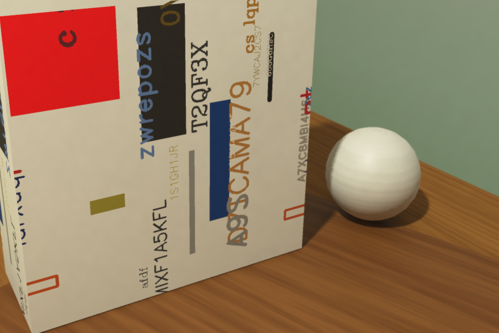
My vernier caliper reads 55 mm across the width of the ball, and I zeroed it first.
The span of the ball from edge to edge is 55 mm.
